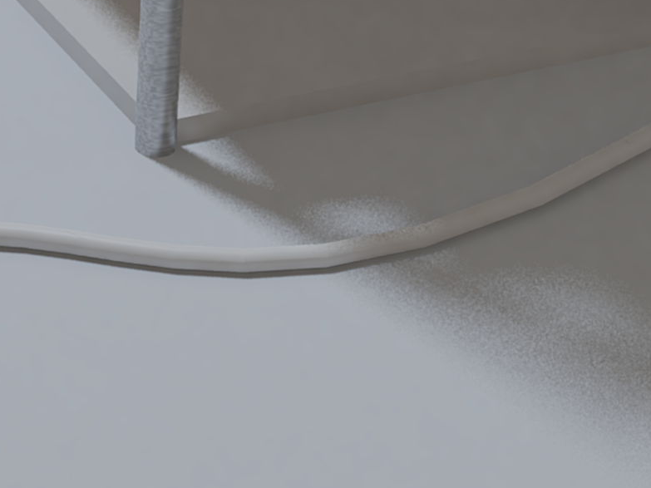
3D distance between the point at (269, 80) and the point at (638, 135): 10.9 cm
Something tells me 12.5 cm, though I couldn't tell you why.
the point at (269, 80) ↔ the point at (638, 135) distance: 10.9 cm
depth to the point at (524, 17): 78.3 cm
